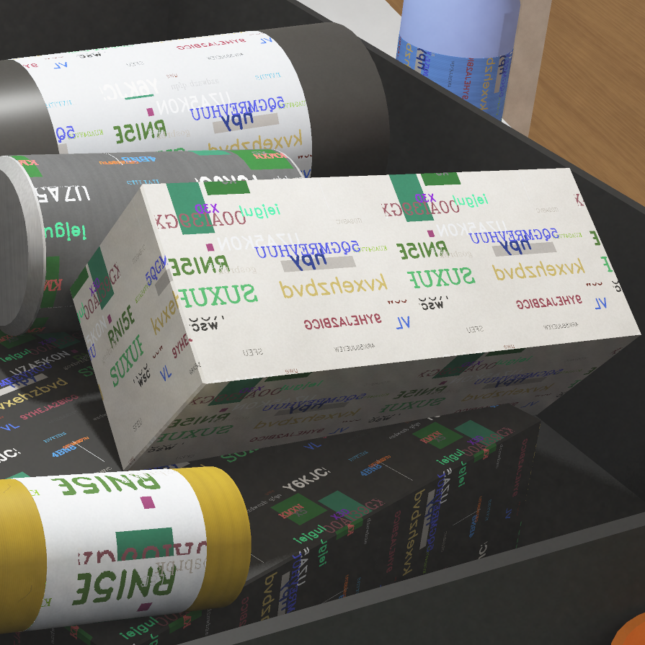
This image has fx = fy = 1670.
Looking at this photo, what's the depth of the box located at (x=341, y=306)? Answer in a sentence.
It's about 55 centimeters away.
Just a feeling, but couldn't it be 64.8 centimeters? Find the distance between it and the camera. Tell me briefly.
Close to 55 centimeters.
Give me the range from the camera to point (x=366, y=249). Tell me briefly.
Depth: 56.7 centimeters.
